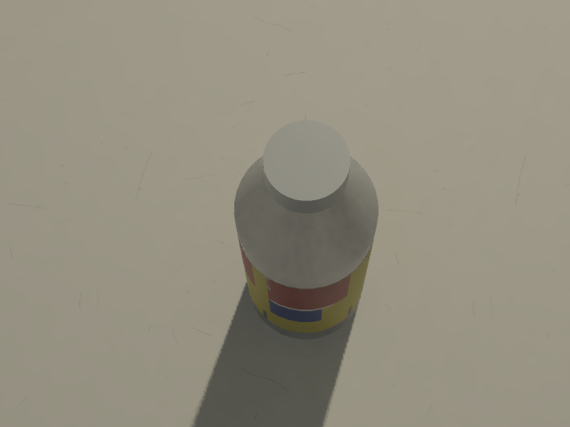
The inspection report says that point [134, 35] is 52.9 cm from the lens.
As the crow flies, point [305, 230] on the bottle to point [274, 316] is 10.3 cm.
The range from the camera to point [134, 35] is 52.9 cm.
